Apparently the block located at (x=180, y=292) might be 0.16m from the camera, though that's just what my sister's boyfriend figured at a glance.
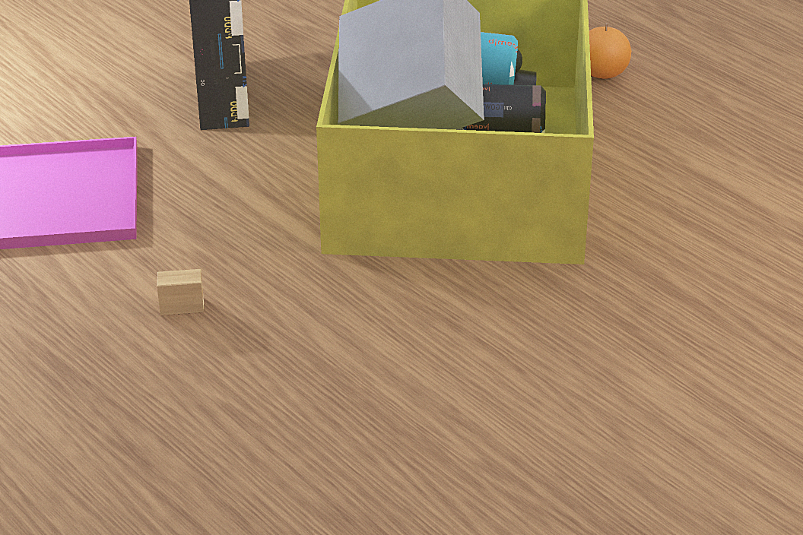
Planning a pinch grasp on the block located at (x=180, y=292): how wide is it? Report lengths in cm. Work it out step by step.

Depth ~ 172.5 cm
Endpoints: (158, 293), (202, 290)
Size in pixels = sqrt((202 - 158)**2 + (293 - 290)**2) = 44 px
Focal length ~ 1610 px
Physical size = depth * size in pixels / focal length = 172.5 * 44 / 1610 = 4.7 cm
